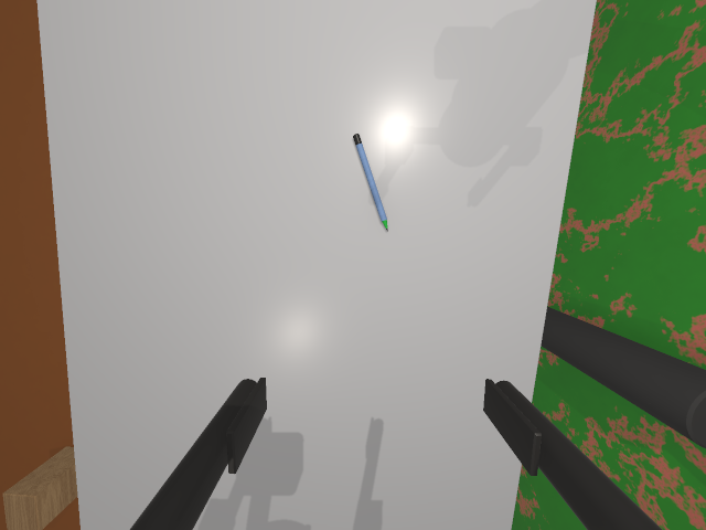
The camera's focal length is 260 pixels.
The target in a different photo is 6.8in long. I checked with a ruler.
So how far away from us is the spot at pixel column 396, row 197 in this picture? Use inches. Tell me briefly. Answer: Somewhere near 12.3in.
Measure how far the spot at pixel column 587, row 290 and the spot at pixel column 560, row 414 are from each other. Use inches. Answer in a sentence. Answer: It's about 11.4in.
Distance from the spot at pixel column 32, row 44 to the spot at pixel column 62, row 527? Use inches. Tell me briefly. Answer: Approximately 91.8in.
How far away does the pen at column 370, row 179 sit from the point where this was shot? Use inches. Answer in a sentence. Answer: That's 11.9in.
